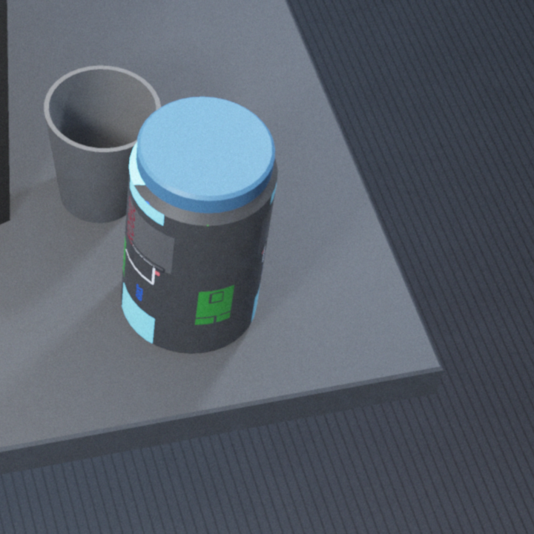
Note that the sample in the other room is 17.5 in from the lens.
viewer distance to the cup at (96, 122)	47.5 in
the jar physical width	3.3 in
